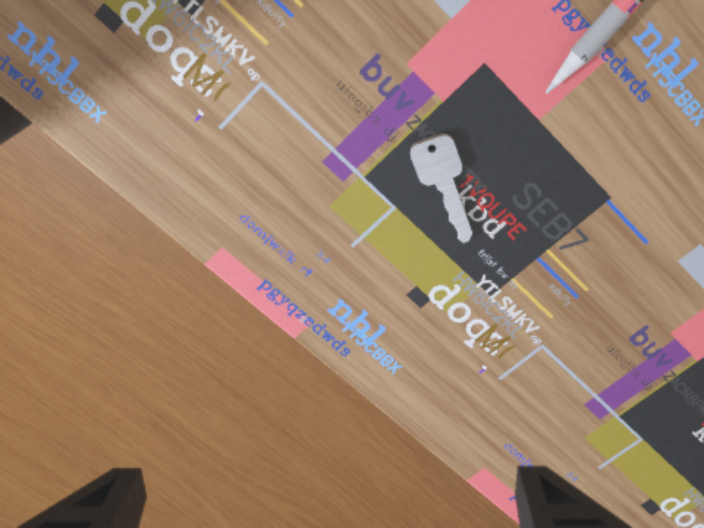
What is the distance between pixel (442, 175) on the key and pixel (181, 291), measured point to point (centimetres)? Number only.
102.1
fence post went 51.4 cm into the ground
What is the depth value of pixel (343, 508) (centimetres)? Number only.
151.4
